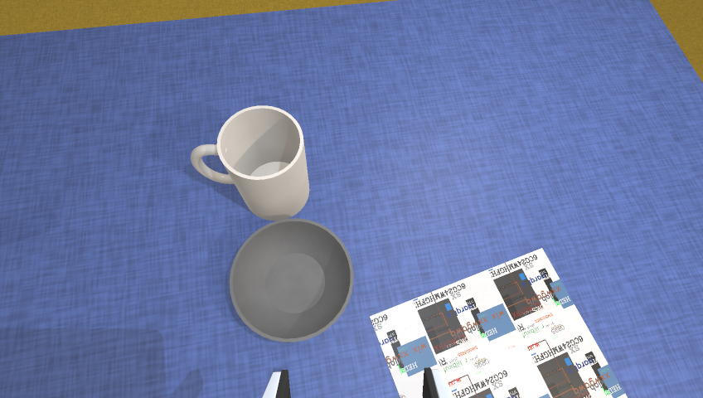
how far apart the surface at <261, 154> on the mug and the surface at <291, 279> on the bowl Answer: Somewhere around 5.5in.
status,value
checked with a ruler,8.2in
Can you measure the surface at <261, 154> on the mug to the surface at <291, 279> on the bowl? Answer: 8.2in
